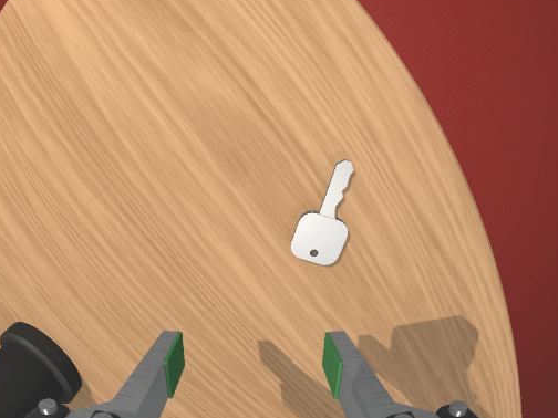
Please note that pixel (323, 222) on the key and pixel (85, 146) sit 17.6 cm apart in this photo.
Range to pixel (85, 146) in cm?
19.2 cm
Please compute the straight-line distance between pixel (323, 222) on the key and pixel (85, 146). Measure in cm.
17.6 cm
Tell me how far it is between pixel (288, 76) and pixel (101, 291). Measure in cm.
22.8 cm
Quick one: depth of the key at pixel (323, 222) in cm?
19.5 cm
